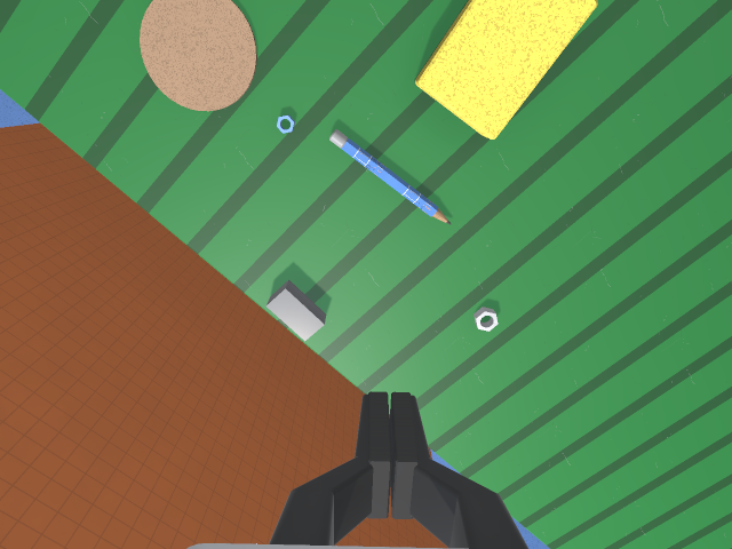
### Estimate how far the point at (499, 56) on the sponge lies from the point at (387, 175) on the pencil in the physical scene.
12 cm.

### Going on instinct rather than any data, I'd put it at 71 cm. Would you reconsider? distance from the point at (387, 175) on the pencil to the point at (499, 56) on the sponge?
12 cm.

